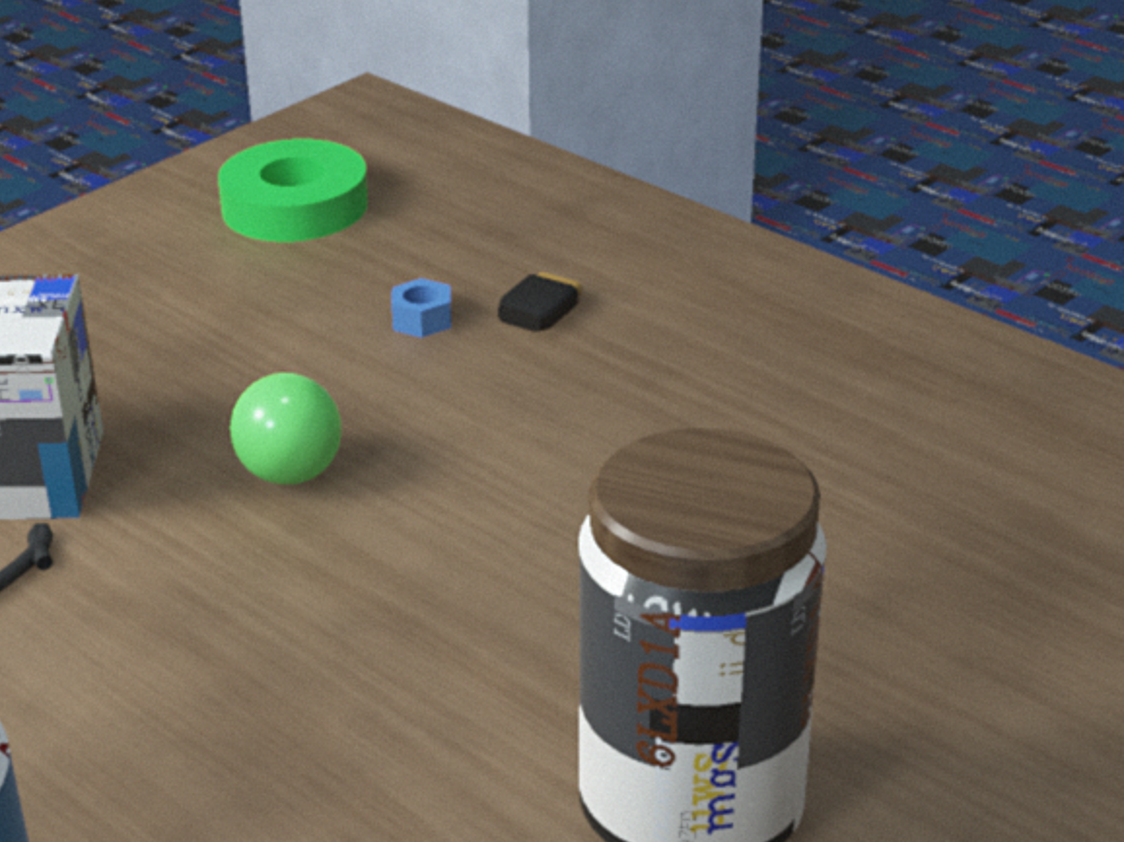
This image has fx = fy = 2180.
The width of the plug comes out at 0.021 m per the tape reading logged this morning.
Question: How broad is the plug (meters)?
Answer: 0.021 m.

